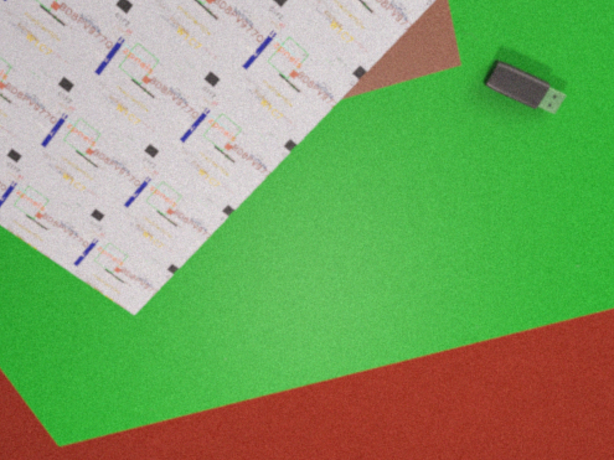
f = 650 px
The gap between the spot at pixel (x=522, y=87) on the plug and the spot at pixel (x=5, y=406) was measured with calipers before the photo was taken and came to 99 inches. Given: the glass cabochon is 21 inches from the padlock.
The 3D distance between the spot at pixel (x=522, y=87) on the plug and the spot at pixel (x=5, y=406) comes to 99 inches.
